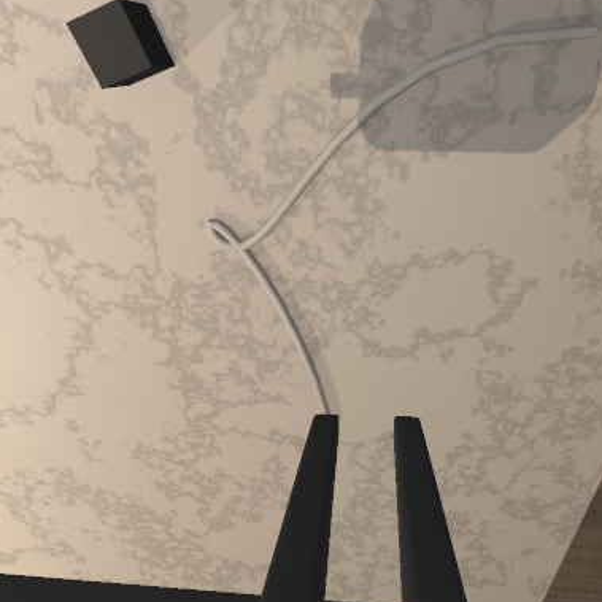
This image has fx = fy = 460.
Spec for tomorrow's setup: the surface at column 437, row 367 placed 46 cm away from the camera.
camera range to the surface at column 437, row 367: 36 cm.
